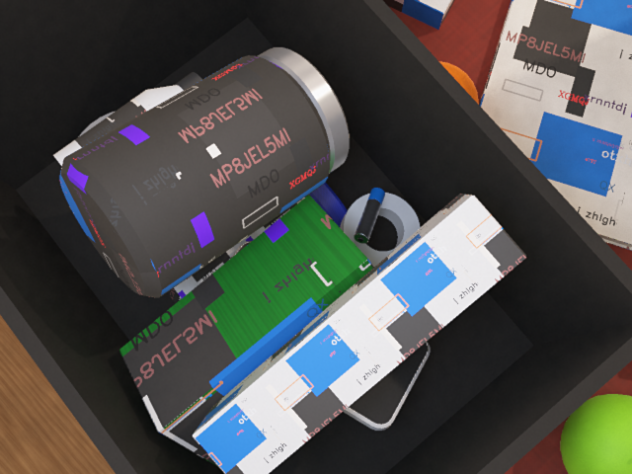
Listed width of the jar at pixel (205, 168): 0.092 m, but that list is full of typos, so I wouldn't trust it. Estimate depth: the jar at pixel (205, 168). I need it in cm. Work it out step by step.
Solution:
Actual size ≈ 8.1 cm
Endpoints: (168, 100), (254, 230)
Size in the image = √((254 − 168)² + (230 − 100)²) = 156 px
Focal length ≈ 740 px
Distance = focal length × actual size / size in the image = 740 × 8.1 / 156 = 38.4 cm
